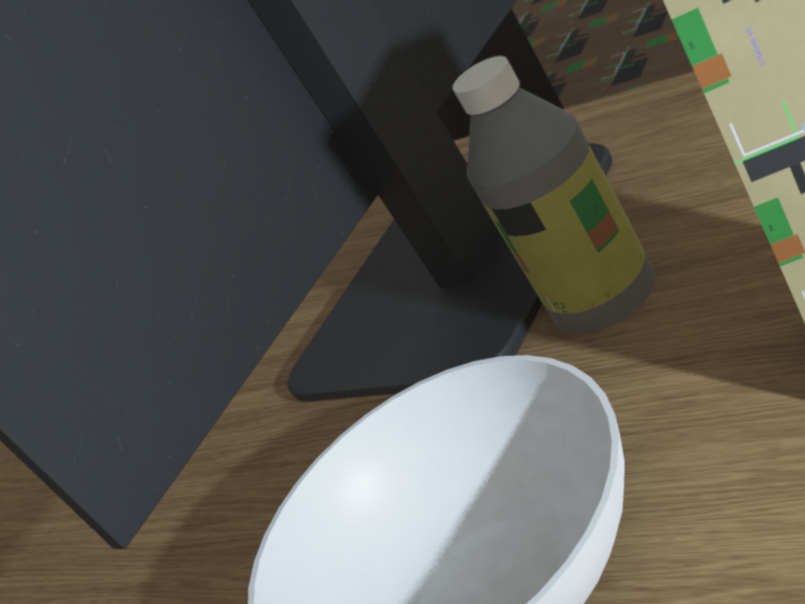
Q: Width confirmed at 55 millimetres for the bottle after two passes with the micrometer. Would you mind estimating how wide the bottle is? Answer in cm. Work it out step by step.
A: True span ≈ 5.5 cm, as given
There's nothing to calculate: the width is 5.5 cm.
